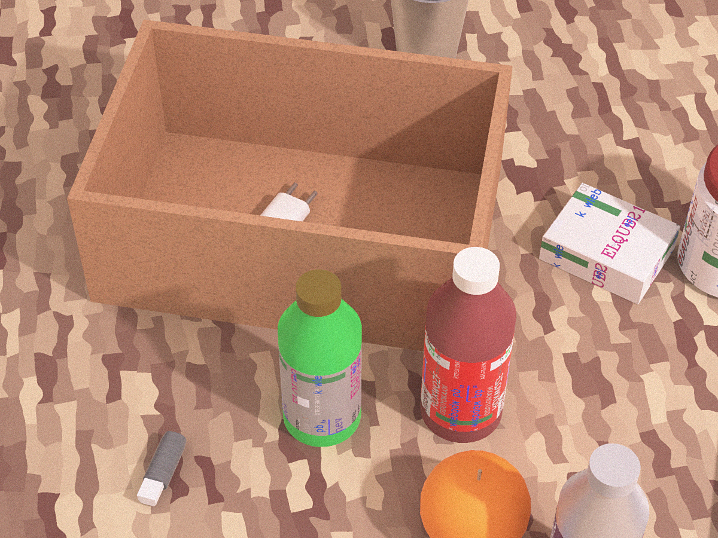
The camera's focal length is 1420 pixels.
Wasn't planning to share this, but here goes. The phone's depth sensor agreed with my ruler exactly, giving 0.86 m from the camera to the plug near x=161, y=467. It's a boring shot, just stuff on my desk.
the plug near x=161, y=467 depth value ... 0.86 m
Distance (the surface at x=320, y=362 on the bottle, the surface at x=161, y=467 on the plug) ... 0.13 m
